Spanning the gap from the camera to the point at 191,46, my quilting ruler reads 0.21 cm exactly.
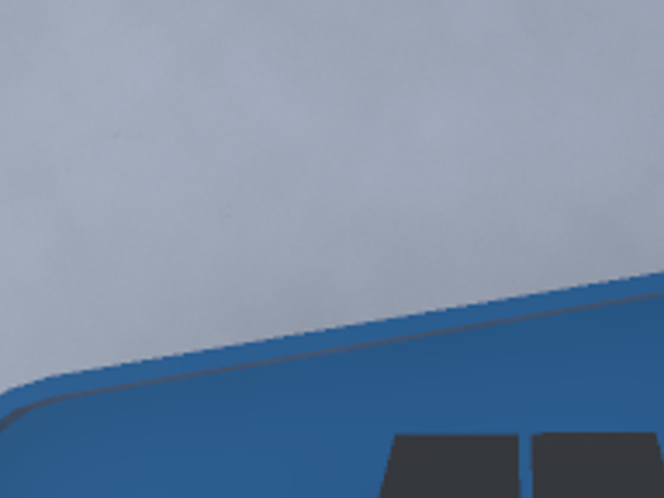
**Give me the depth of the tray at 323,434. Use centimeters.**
~35.1 cm

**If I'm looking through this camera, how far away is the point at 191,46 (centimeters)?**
It looks closer to 36.9 cm, so I'd double-check that 0.21 cm.

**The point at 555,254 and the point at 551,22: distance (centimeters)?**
~6.3 cm

